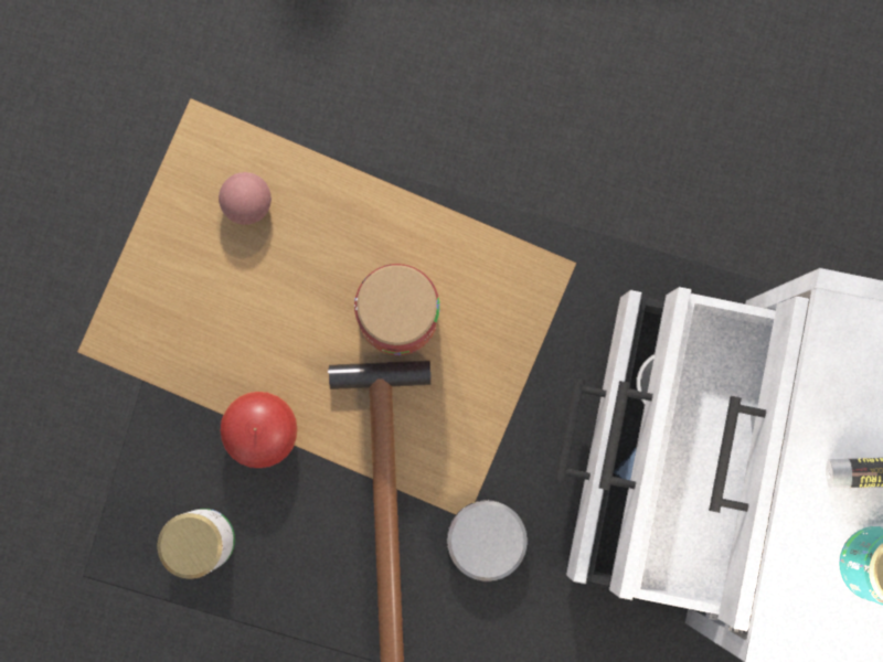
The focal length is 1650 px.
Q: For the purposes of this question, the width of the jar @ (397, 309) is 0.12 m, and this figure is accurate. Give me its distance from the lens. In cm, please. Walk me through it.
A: True size = 12.0 cm (given)
Edges: (354, 309), (439, 309)
Size in the image = 439 - 354 = 85 px
Distance = focal length · true size / size in the image = 1650 · 12.0 / 85 = 232.9 cm
